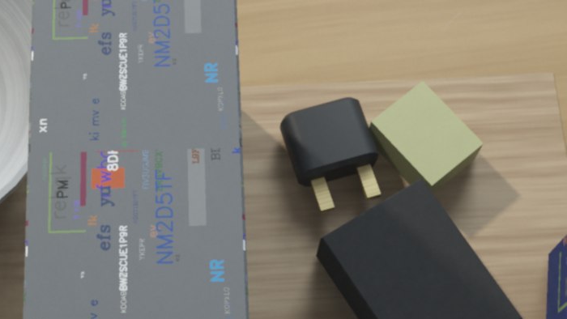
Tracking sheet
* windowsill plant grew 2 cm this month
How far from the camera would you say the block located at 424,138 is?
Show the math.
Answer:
Real size ~ 4.2 cm
Opposite edges: (391, 105), (455, 174)
Size in the image = sqrt((455 - 391)**2 + (174 - 105)**2) = 94 px
Focal length ~ 1150 px
Depth = focal length * real size / size in the image = 1150 * 4.2 / 94 = 51.4 cm
